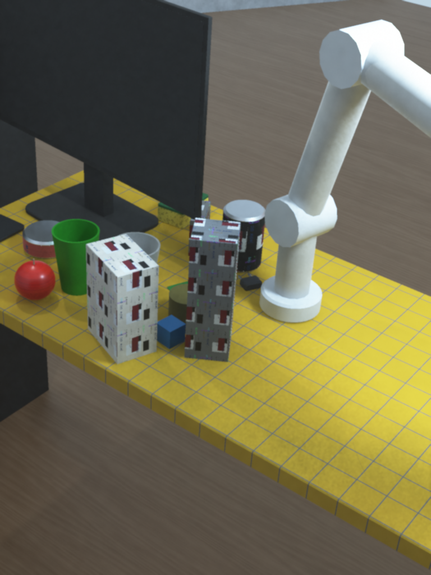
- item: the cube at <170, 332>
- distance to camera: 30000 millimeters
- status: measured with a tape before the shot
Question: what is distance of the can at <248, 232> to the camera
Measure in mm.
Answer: About 1569 millimeters.

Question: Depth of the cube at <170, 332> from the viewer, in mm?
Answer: Roughly 1406 millimeters. The 30000 millimeters figure must have the wrong number or unit.

